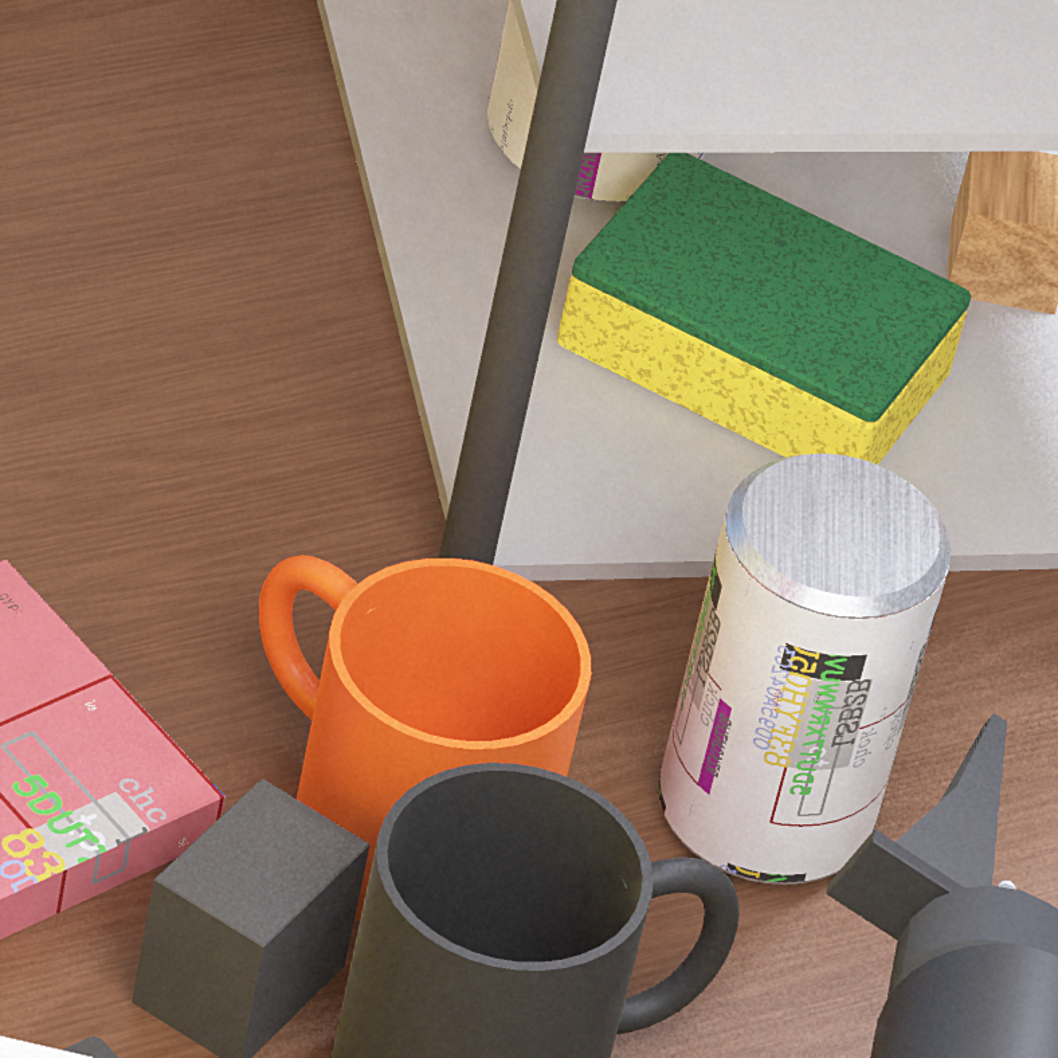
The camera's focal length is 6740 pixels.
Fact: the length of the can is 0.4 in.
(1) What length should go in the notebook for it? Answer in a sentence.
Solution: That 0.4 in doesn't fit this picture. I'd estimate 0.4ft.
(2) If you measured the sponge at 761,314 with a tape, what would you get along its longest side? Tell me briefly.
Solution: Probably 0.4ft.
